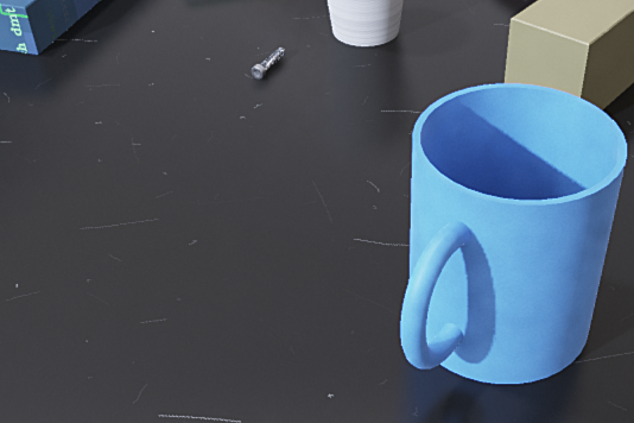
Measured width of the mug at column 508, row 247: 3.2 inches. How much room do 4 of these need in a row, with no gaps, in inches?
12.8 inches
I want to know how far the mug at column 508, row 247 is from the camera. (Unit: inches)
Approx. 13.5 inches
